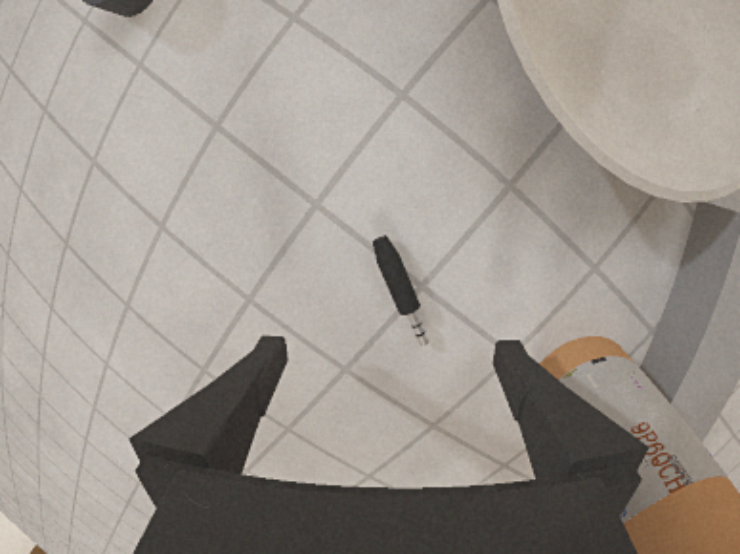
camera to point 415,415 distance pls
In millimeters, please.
142 millimetres

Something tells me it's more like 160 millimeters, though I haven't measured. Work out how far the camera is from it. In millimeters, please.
142 millimetres

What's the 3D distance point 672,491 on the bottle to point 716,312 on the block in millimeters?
68 millimetres

